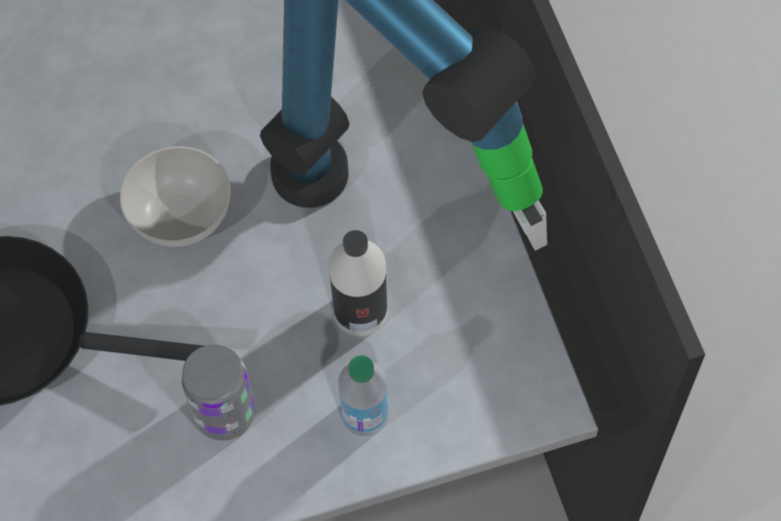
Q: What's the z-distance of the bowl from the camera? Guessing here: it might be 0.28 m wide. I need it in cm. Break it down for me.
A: Real size ≈ 14.4 cm
Opposite edges: (120, 196), (230, 196)
Size in the image = 230 - 120 = 110 px
Focal length ≈ 1600 px
Distance from the camera = focal length * real size / size in the image = 1600 * 14.4 / 110 = 209.5 cm
